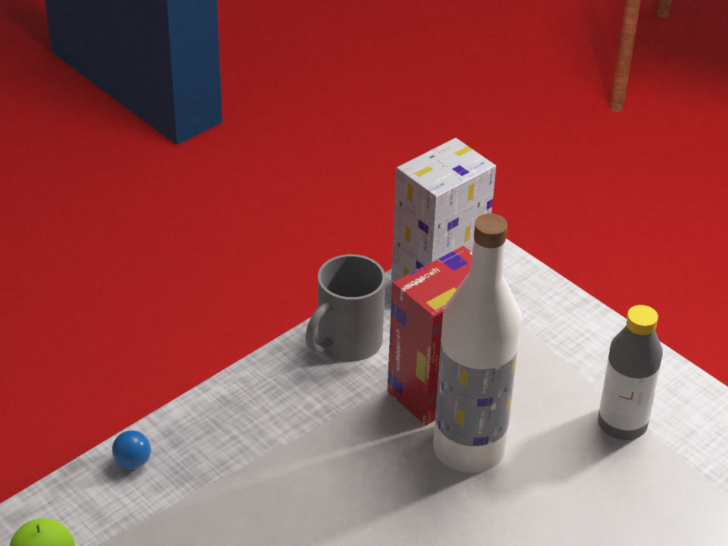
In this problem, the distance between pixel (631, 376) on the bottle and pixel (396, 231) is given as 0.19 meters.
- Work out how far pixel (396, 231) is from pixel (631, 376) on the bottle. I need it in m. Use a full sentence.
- Pixel (631, 376) on the bottle and pixel (396, 231) are 0.19 meters apart.
